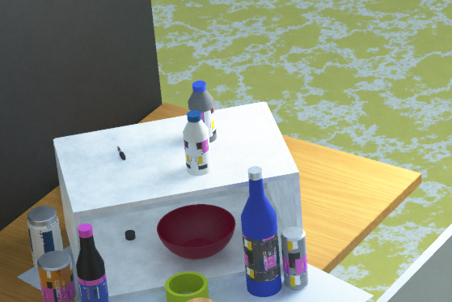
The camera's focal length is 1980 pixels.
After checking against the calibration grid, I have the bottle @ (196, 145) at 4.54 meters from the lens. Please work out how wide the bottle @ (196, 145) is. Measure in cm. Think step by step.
Distance: about 454.0 cm, as given
Endpoints: (184, 144), (208, 141)
Size in pixels = sqrt((208 - 184)^2 + (144 - 141)^2) = 24 px
Real size = distance * size in pixels / focal length = 454.0 * 24 / 1980 = 5.5 cm
